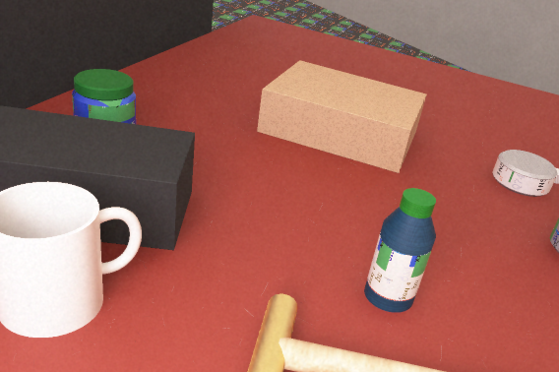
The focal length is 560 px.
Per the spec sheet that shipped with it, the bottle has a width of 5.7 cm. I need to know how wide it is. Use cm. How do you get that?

Actual span = 5.7 cm (from the question)
So the width is 5.7 cm.
